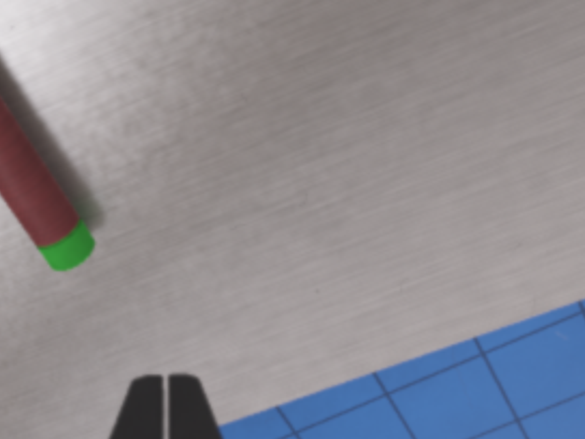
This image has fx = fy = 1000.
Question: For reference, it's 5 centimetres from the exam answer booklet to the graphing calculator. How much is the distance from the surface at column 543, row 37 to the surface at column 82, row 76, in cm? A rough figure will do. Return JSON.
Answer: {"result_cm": 11}

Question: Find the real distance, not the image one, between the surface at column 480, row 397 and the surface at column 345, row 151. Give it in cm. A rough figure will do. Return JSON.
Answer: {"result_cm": 10}

